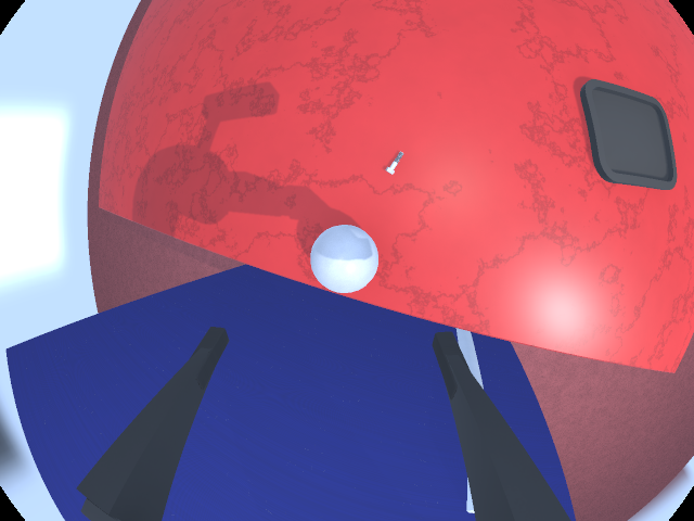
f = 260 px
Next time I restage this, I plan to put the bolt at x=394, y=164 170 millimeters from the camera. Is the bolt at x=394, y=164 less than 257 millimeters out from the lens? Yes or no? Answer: Yes.
